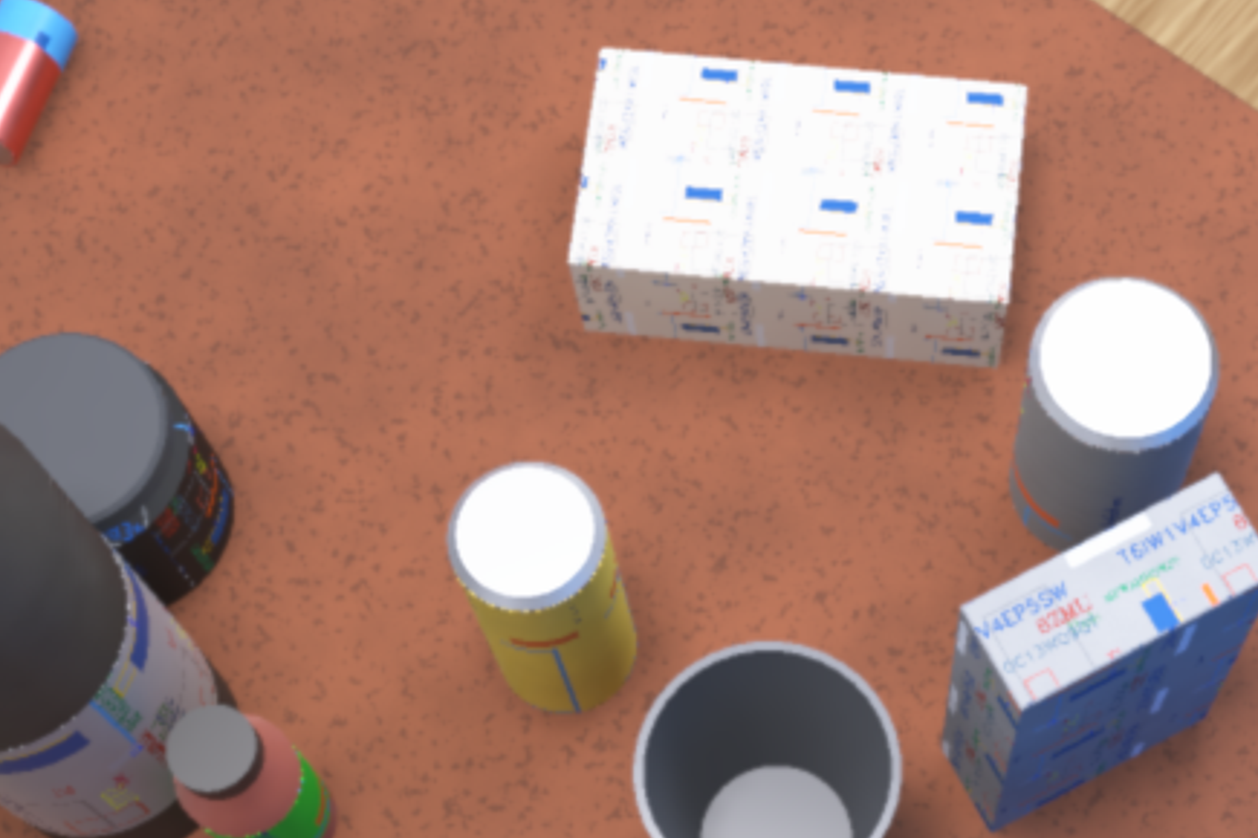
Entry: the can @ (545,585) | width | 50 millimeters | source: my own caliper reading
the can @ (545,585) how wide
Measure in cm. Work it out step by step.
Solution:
Physical size = 5.0 cm, as given
There's nothing to calculate: the width is 5.0 cm.
